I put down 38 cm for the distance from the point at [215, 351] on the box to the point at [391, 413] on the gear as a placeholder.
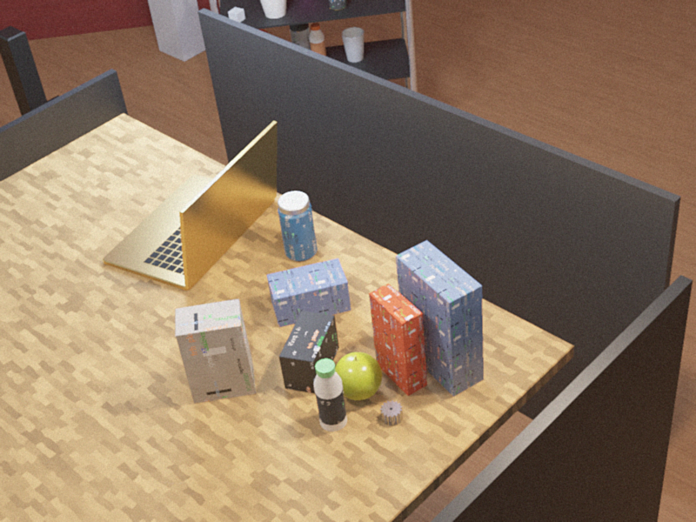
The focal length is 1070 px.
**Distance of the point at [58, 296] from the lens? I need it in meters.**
2.08 meters

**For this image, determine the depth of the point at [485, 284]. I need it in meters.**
2.41 meters

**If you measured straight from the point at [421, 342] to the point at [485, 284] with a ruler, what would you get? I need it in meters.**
0.71 meters

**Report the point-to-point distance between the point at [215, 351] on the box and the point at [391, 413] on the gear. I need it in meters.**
0.31 meters

